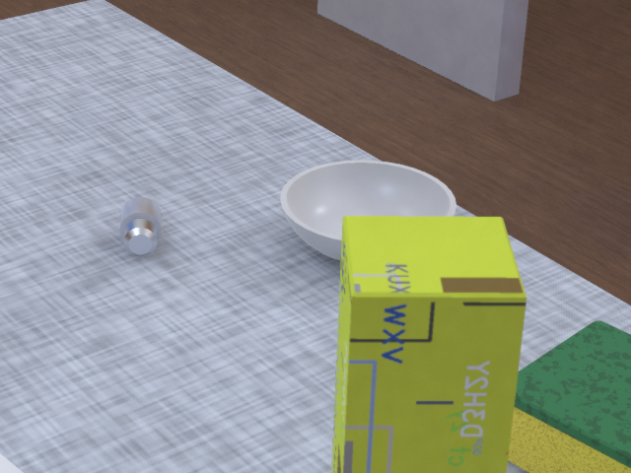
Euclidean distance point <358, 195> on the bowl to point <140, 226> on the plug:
12 centimetres
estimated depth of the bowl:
78 centimetres
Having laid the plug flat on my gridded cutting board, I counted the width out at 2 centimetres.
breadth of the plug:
2 centimetres
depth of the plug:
73.3 centimetres
